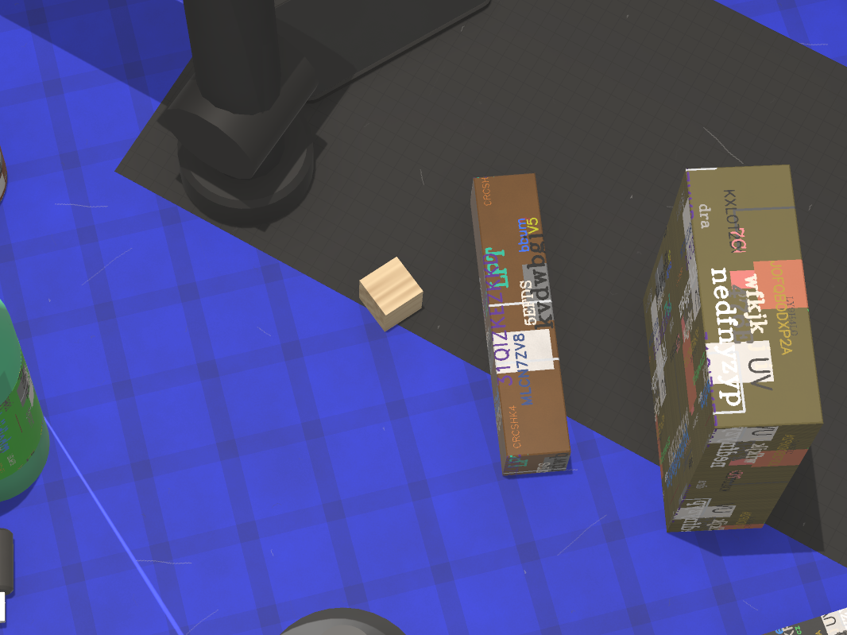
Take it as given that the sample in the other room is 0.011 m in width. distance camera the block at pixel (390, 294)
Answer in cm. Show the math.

Actual size: about 3.5 cm
Edge pixels: (368, 309), (412, 279)
Size in the image = sqrt((412 - 368)^2 + (309 - 279)^2) = 53 px
Focal length: about 2400 px
Depth = focal length * actual size / size in the image = 2400 * 3.5 / 53 = 158.5 cm
